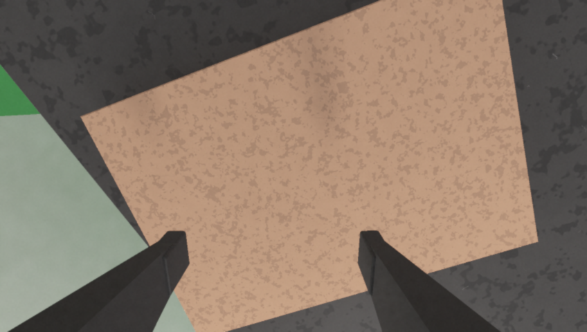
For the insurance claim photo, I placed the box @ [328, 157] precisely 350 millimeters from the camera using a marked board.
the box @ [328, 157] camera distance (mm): 350
